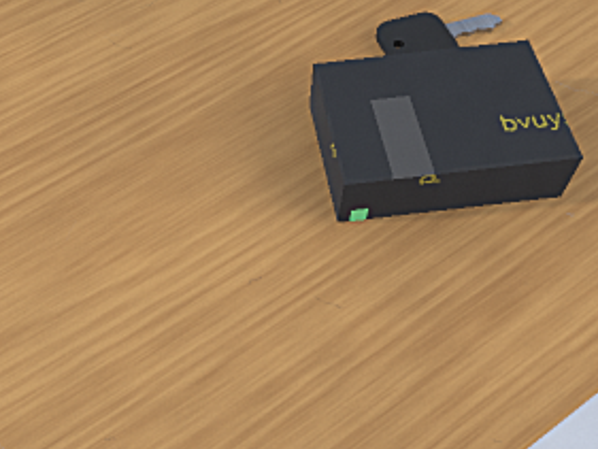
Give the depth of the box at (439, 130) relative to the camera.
~23.8 cm
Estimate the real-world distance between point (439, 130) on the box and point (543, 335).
~6.7 cm
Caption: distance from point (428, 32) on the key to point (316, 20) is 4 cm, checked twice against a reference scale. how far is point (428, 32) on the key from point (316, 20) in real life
4 cm
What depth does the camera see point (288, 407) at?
~20 cm
